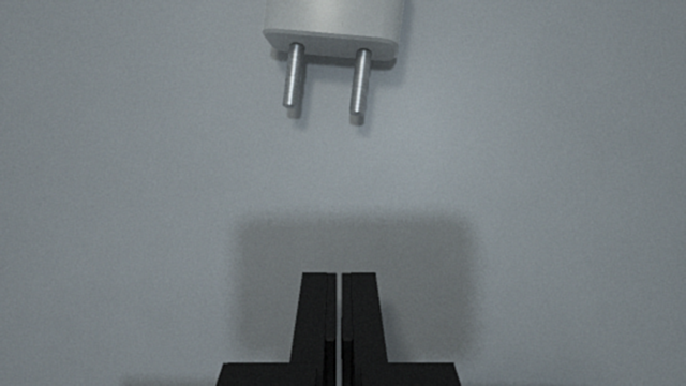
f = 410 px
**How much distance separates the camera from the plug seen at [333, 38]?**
Looks like 108 mm.

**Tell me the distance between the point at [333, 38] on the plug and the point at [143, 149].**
70 mm or so.

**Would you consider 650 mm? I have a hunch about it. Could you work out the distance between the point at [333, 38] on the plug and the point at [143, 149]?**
That's roughly 70 mm.

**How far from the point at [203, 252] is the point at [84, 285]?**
It comes to 41 mm.

